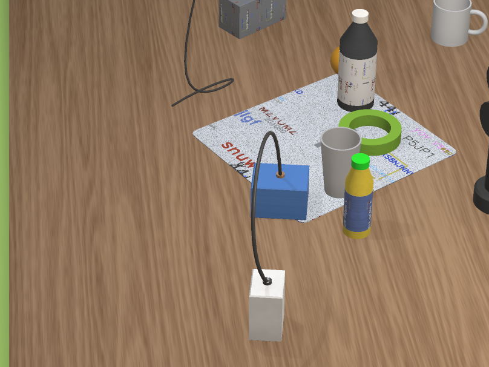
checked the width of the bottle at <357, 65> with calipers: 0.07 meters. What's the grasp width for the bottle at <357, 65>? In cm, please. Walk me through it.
Physical size: about 7.0 cm, as given
There's nothing to calculate: the width is 7.0 cm.
